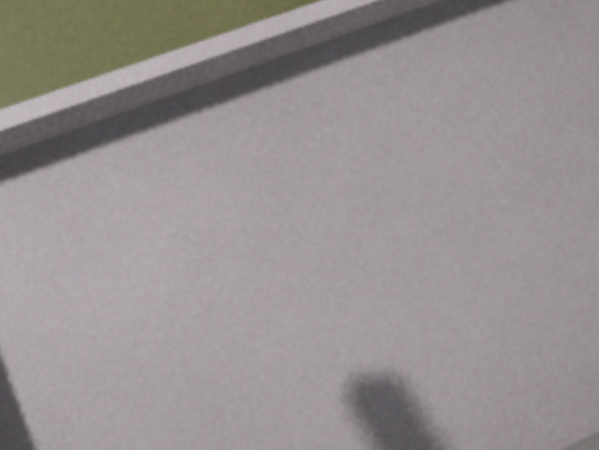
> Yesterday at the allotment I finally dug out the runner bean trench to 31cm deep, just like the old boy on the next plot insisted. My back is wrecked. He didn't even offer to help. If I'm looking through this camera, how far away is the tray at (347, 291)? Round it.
Approximately 28cm
